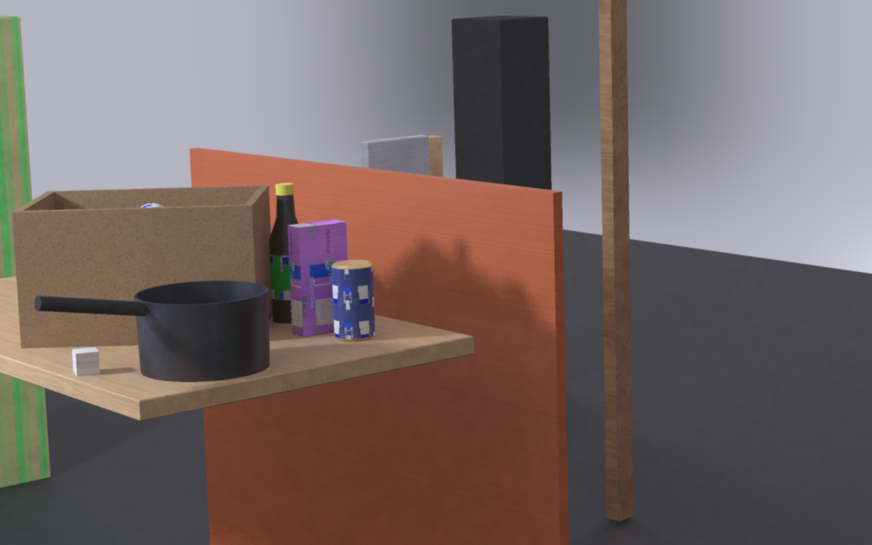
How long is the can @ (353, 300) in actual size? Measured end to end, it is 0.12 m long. 0.12 m
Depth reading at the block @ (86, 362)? 2.65 m
